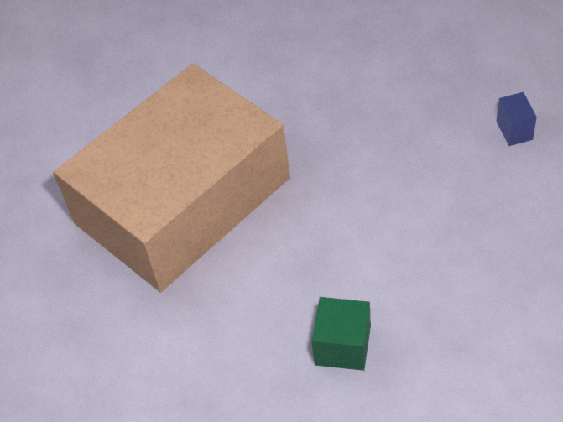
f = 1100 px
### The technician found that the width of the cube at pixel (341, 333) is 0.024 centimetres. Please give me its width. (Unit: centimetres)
0.024 centimetres can't be right. It looks like about 5.4 centimetres.

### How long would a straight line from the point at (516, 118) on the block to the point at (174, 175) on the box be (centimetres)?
38.7 centimetres.

